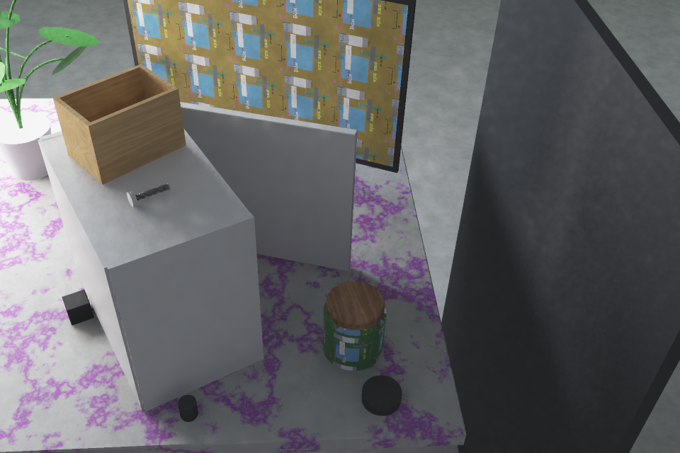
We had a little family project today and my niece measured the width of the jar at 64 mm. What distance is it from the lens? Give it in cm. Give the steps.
Physical span ≈ 6.4 cm (given)
Endpoints: (323, 326), (384, 326)
Apparent span = 384 - 323 = 61 px
Focal length ≈ 720 px
Depth = focal length × physical span / apparent span = 720 × 6.4 / 61 = 75.5 cm
